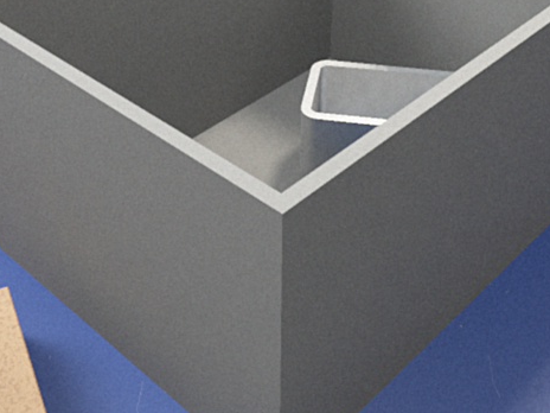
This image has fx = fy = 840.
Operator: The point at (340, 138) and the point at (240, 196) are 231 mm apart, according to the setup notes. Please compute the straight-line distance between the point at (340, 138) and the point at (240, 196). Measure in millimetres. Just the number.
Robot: 231
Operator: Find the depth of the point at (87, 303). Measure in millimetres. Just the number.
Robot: 443
